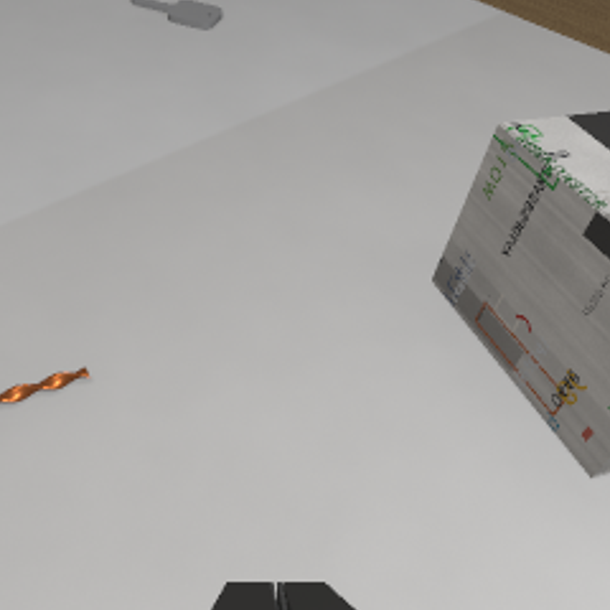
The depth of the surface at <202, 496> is 7 inches.
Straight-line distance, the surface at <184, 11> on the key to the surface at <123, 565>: 13 inches.
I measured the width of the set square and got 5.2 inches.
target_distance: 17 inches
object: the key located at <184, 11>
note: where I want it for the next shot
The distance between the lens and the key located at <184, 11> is 15.6 inches.
